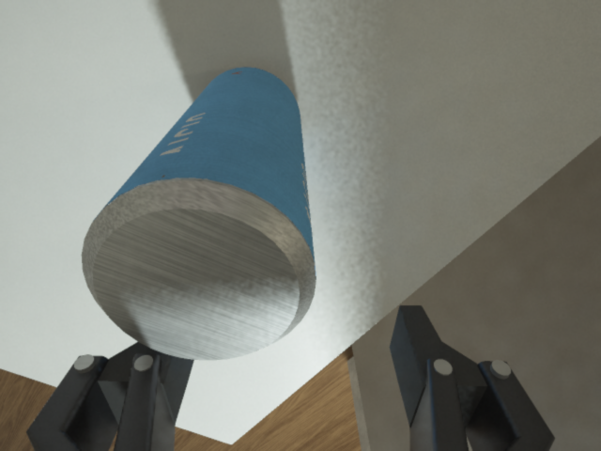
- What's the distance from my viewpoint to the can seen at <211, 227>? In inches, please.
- That's 2.8 inches.
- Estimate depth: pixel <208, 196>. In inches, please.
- The depth is 2.8 inches.
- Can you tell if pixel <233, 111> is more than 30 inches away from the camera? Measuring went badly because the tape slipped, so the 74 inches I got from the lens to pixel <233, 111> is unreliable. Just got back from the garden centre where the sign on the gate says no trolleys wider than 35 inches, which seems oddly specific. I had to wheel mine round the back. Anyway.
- No.
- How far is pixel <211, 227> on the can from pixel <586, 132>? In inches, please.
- Just about 8.9 inches.
